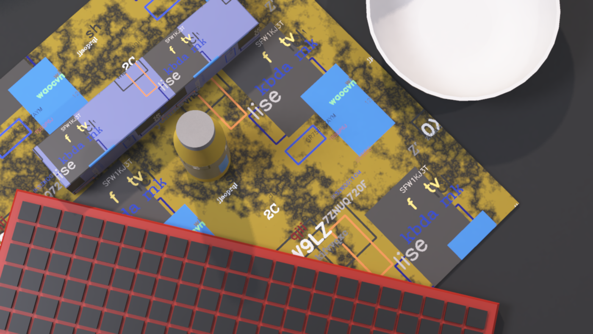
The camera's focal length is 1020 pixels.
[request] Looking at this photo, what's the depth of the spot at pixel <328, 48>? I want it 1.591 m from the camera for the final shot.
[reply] 0.939 m
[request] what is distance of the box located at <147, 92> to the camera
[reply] 0.891 m
